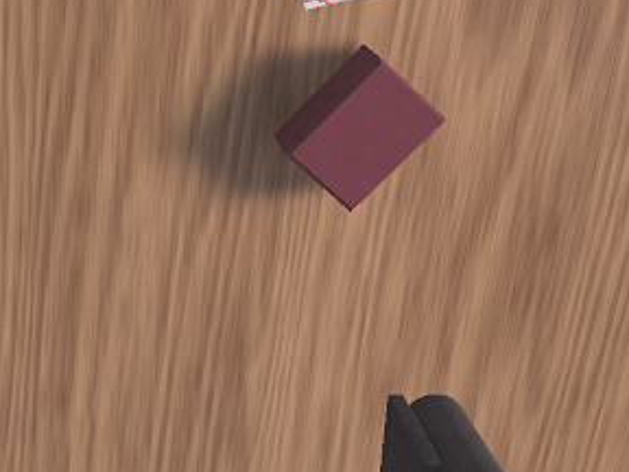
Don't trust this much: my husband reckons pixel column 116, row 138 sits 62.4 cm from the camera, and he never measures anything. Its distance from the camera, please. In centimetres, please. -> 30.2 centimetres
